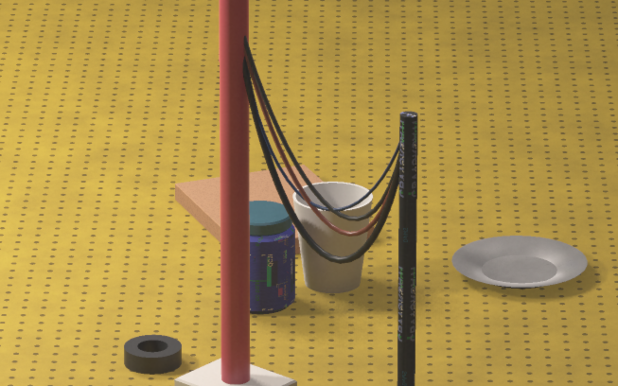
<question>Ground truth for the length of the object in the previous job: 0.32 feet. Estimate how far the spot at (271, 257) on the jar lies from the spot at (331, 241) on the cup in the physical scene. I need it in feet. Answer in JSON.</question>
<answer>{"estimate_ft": 0.3}</answer>
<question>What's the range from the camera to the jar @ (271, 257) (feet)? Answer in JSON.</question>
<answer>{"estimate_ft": 15.9}</answer>
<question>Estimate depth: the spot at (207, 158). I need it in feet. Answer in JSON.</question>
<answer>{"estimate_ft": 17.4}</answer>
